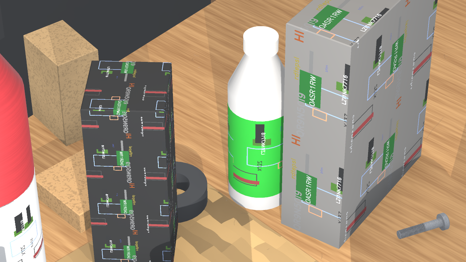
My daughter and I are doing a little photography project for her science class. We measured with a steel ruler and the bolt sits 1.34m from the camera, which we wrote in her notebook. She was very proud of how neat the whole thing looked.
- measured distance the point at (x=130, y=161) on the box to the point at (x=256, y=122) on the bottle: 0.154m
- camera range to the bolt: 1.34m
